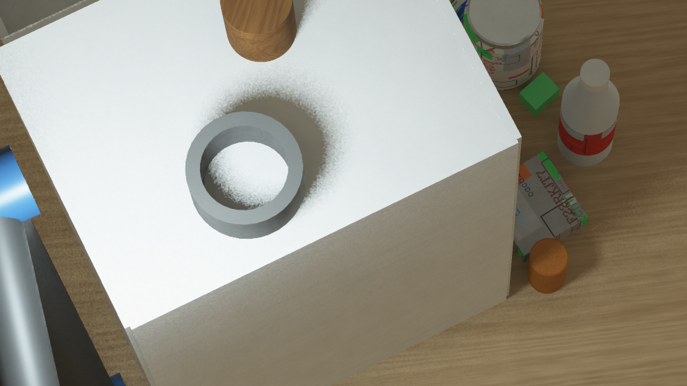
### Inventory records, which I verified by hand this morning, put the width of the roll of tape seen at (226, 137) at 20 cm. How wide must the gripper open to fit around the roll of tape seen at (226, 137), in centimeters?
20 cm wide.

